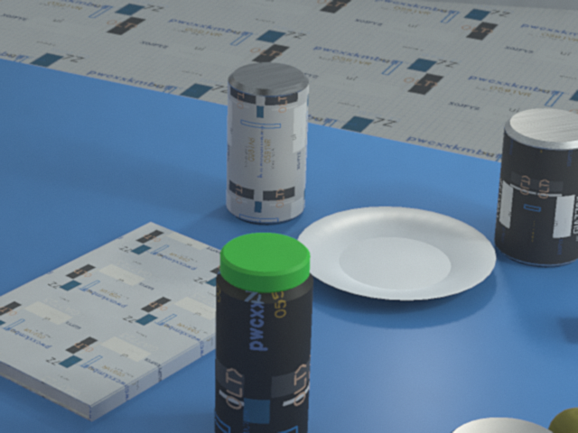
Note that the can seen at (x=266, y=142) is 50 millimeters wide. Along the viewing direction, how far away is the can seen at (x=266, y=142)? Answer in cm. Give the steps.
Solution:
Physical size ≈ 5.0 cm (your figure)
Edges: (226, 143), (306, 144)
Apparent size = √((306 − 226)² + (144 − 143)²) = 80 px
Focal length ≈ 1750 px
Depth = focal length × physical size ÷ apparent size = 1750 × 5.0 ÷ 80 = 109.4 cm
